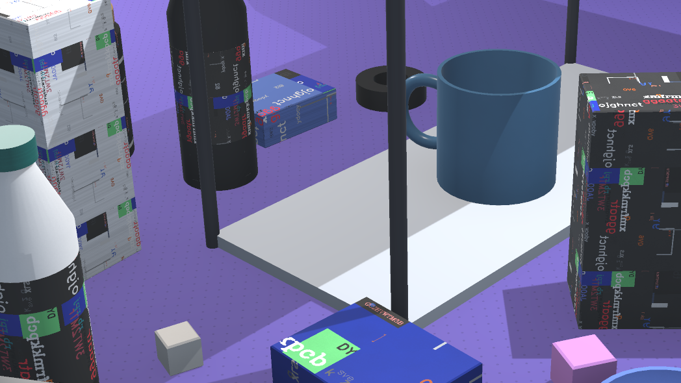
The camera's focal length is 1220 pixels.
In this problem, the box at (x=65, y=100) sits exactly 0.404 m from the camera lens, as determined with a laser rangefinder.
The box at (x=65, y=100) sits 0.404 m from the camera.
